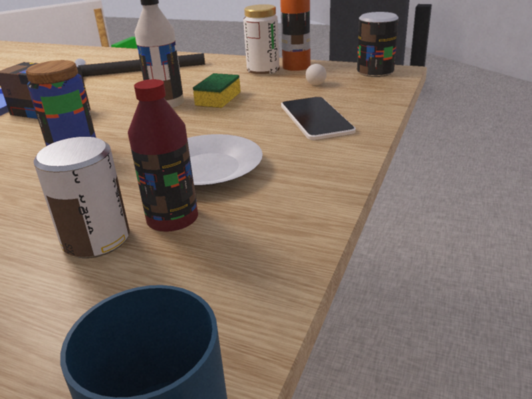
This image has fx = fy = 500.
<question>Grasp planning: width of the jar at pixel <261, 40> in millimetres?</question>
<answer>I'd say 66 mm.</answer>
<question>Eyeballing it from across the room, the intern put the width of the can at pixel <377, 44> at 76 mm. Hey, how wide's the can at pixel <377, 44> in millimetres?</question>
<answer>About 72 mm across.</answer>
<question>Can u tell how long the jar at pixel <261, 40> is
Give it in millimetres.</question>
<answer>Roughly 135 mm at its longest.</answer>
